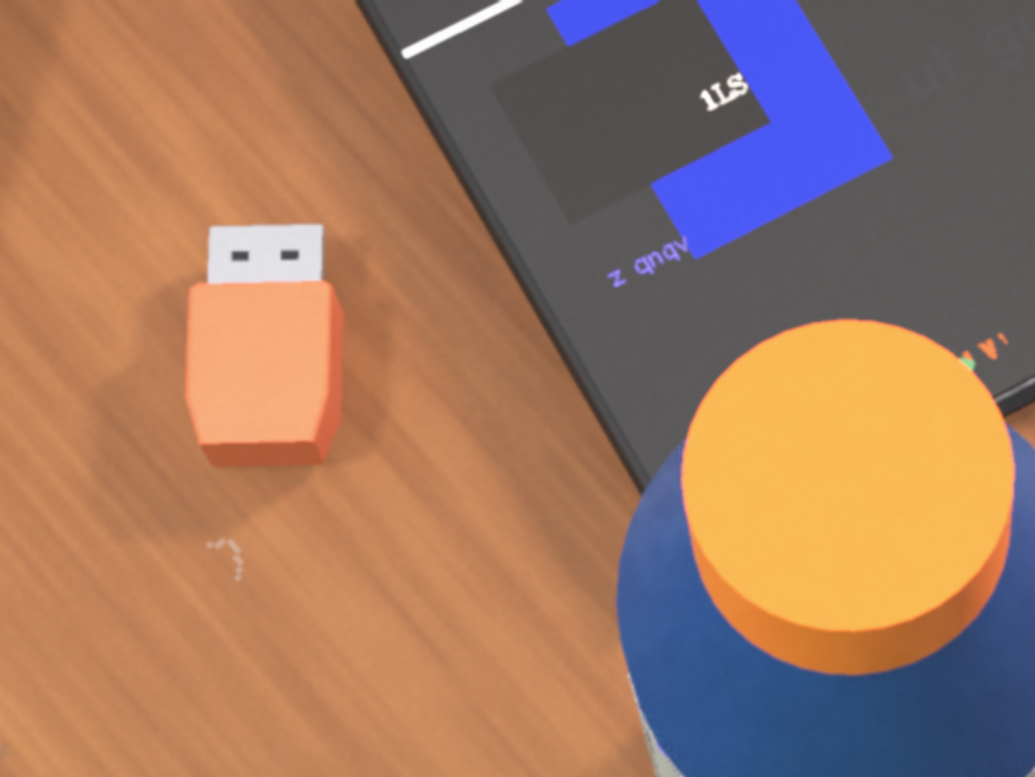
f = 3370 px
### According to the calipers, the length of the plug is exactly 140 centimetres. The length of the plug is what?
Roughly 3.1 centimetres. The 140 centimetres figure must have the wrong number or unit.

